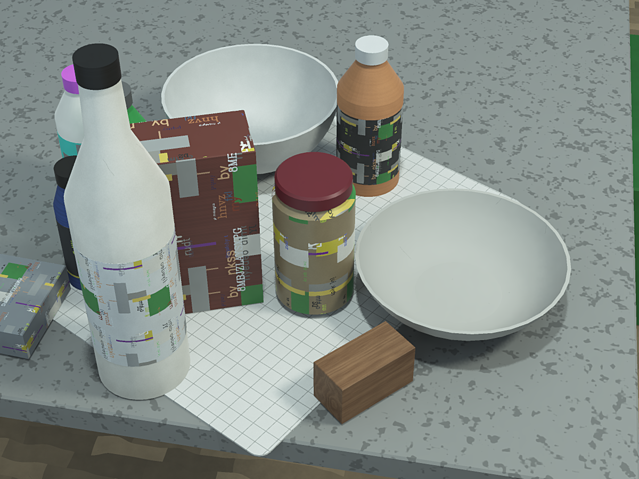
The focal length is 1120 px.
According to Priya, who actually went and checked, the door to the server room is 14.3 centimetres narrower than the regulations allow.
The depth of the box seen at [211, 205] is 90.4 centimetres.
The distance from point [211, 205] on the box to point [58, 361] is 18.8 centimetres.
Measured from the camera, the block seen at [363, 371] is 87.4 centimetres away.
